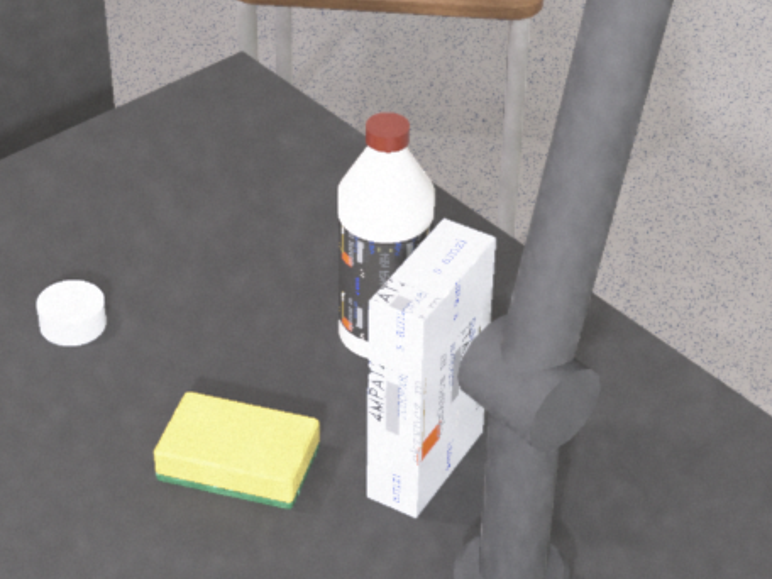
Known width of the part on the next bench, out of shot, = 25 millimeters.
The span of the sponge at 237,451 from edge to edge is 65 millimeters.
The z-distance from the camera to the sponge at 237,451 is 1277 millimeters.
